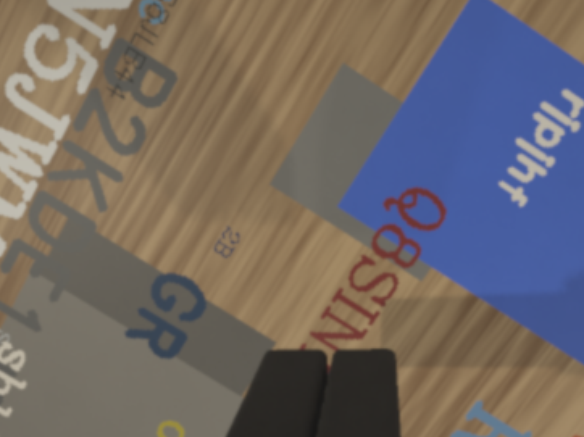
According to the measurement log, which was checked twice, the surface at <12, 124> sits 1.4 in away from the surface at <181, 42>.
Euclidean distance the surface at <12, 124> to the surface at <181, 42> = 1.4 in
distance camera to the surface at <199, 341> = 4.6 in
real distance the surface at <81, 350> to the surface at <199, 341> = 0.9 in
